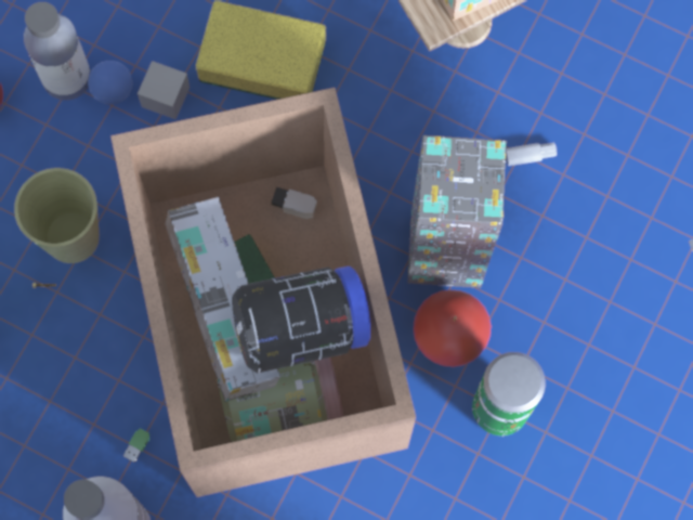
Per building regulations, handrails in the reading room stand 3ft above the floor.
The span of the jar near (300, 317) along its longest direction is 0.4ft.
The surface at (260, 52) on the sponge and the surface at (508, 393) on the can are 1.4ft apart.
